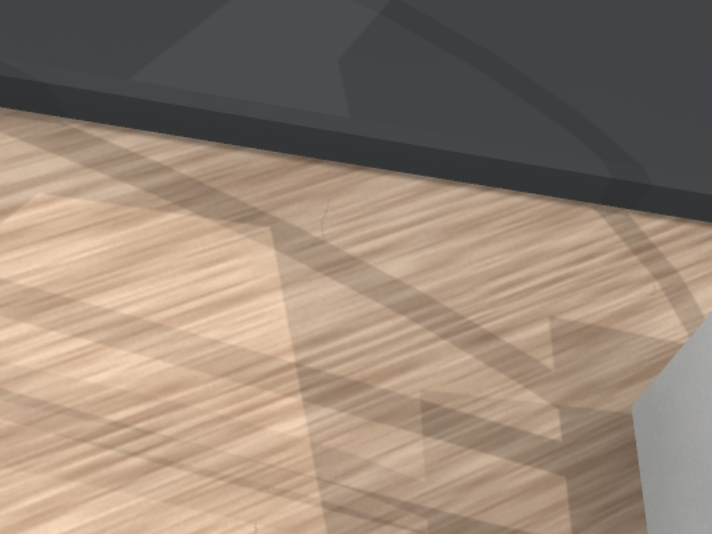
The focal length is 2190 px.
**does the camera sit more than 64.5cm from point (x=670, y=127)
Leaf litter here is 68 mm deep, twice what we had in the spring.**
no

